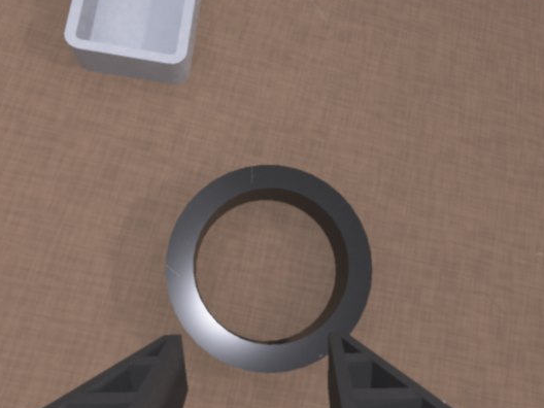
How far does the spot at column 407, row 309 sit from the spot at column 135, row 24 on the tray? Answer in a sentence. The segment joining the spot at column 135, row 24 on the tray and the spot at column 407, row 309 has a length of 225 millimetres.
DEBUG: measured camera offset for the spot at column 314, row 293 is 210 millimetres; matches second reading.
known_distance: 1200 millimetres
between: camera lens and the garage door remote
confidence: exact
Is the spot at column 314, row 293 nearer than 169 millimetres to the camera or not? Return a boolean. False
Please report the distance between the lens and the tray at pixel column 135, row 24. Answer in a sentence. The tray at pixel column 135, row 24 has a depth from the camera of 233 millimetres.
